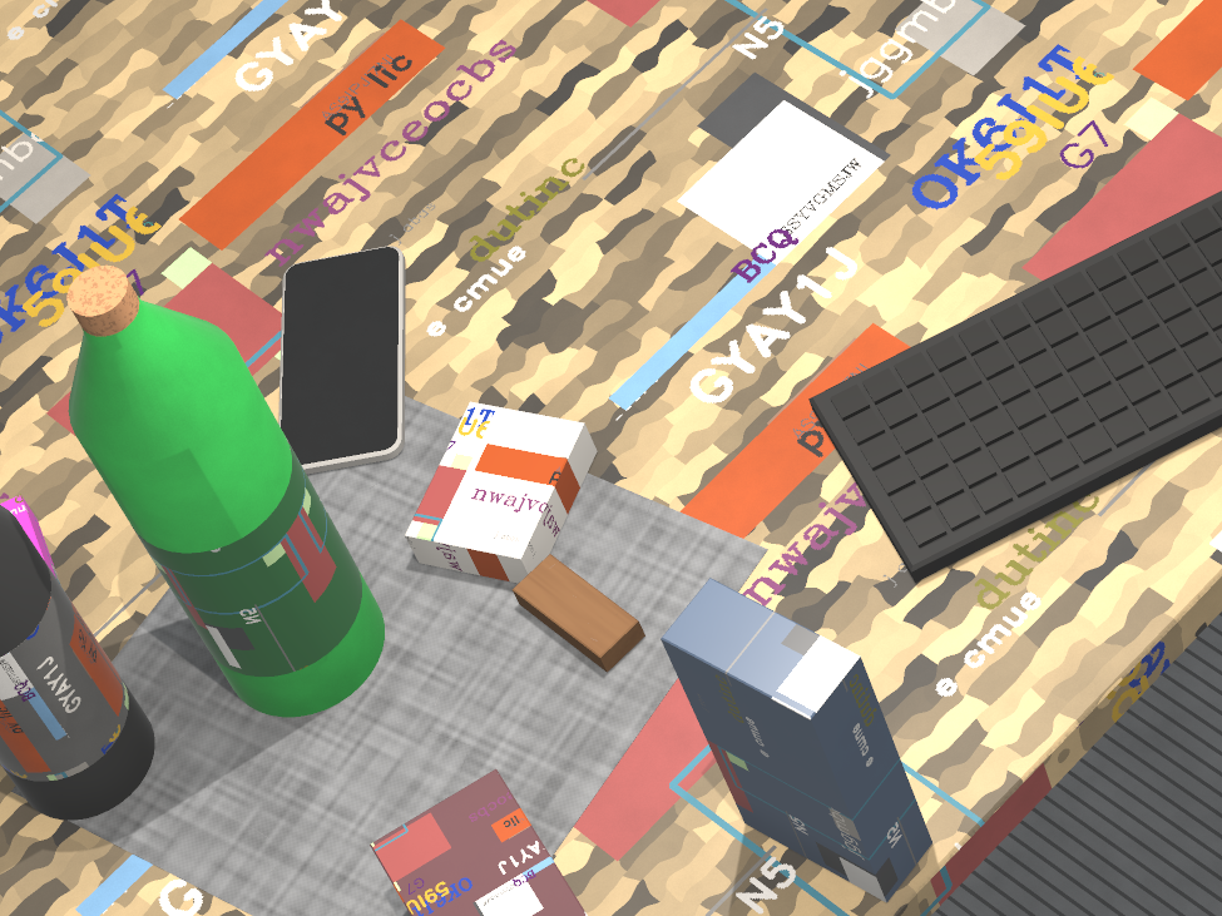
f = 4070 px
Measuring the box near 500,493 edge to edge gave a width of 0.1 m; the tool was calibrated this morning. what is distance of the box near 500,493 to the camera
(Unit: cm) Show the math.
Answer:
Physical size ≈ 10.0 cm (given)
Opposite edges: (440, 464), (563, 521)
Size in pixels = √((563 − 440)² + (521 − 464)²) = 136 px
Depth = focal length × physical size / size in pixels = 4070 × 10.0 / 136 = 299.3 cm
